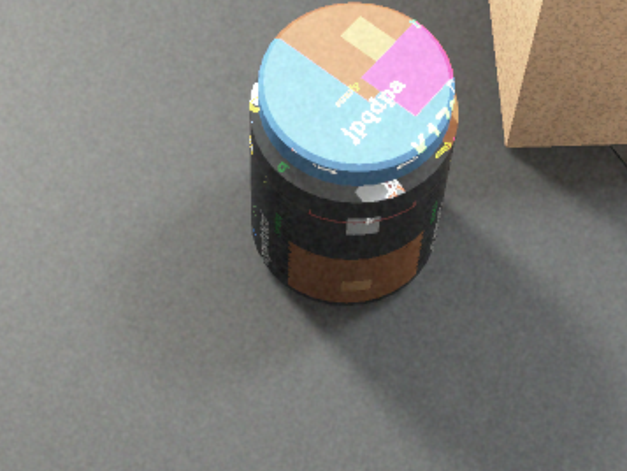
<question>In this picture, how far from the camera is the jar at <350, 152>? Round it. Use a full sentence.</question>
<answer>The depth at the jar at <350, 152> is 63 cm.</answer>
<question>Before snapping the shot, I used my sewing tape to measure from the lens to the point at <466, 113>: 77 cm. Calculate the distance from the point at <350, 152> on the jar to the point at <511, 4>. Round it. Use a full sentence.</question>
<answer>The segment joining the point at <350, 152> on the jar and the point at <511, 4> has a length of 14 cm.</answer>
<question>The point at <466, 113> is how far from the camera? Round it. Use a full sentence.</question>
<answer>The camera sees the point at <466, 113> at a depth of 77 cm.</answer>
